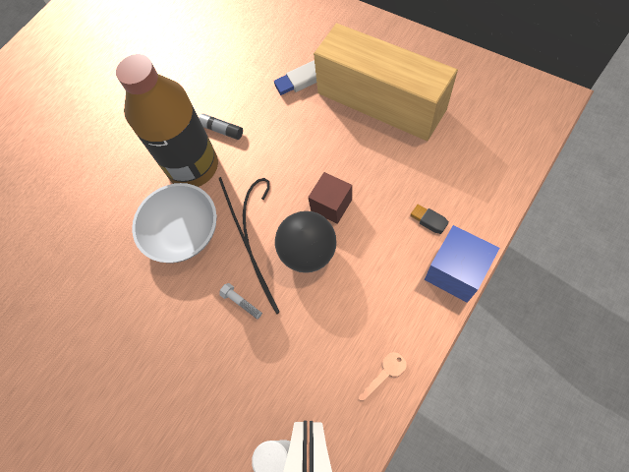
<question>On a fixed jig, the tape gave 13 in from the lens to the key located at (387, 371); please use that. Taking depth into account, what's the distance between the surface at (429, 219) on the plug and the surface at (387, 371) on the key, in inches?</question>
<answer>About 5 in</answer>
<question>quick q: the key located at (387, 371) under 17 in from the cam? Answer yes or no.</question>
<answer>Yes</answer>
